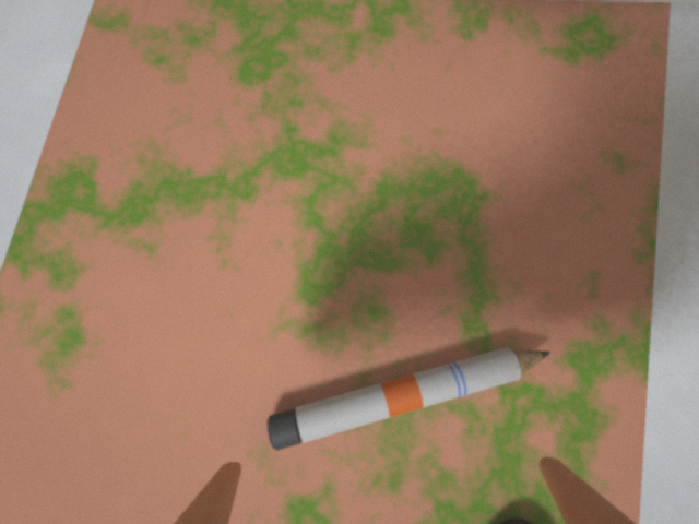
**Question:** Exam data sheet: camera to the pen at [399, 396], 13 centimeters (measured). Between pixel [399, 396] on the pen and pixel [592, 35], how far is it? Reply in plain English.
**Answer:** Straight line: 16.5 centimeters.

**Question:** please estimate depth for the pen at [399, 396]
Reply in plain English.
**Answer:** You said it's 13 centimeters.

